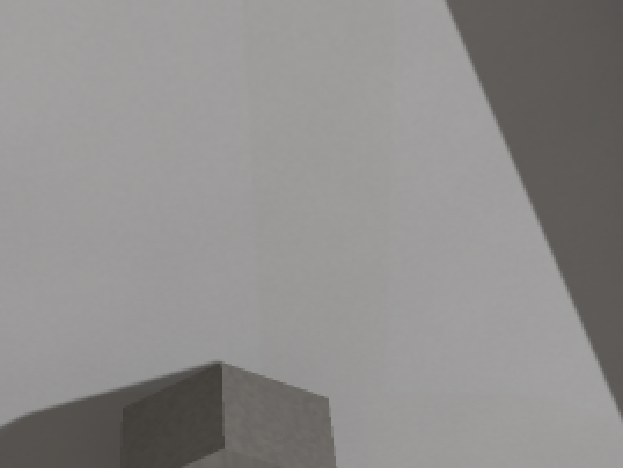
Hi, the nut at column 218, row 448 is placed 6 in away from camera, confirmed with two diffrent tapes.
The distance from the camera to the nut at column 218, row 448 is 6 in.
